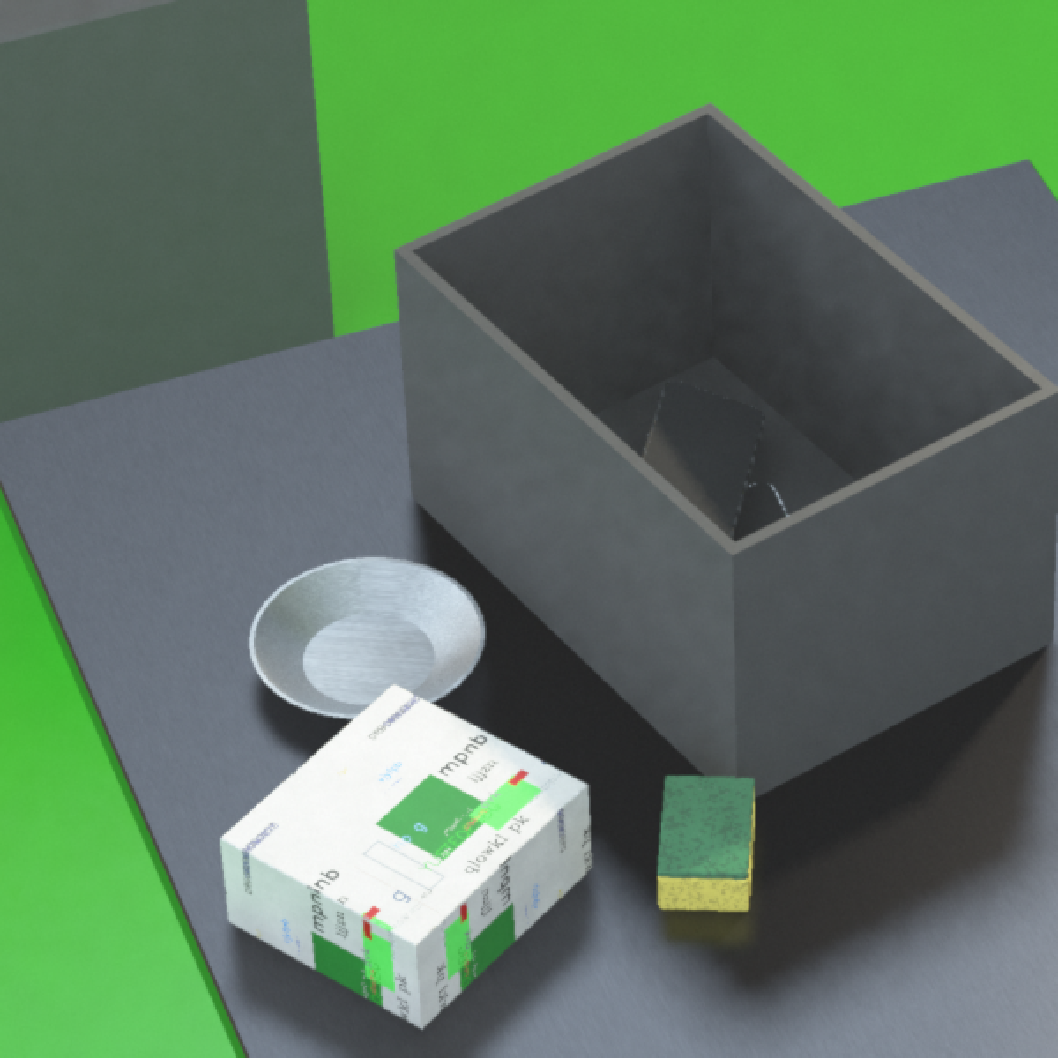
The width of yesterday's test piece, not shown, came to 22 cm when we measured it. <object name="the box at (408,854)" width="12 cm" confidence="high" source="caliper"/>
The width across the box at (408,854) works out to 12 cm.
